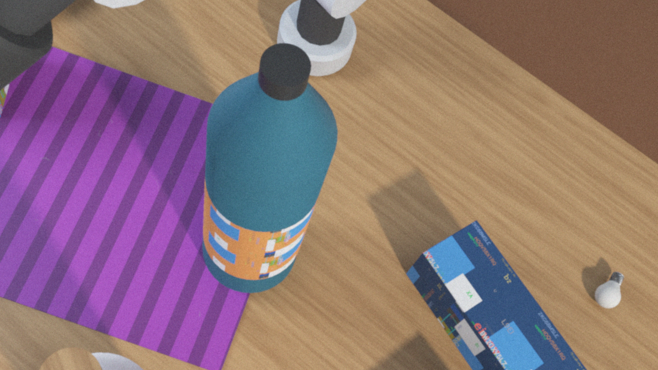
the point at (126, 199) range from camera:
73.3 cm
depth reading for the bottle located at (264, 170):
49.7 cm
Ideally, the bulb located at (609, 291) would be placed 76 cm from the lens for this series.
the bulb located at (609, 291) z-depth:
75 cm
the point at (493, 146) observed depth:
82.5 cm
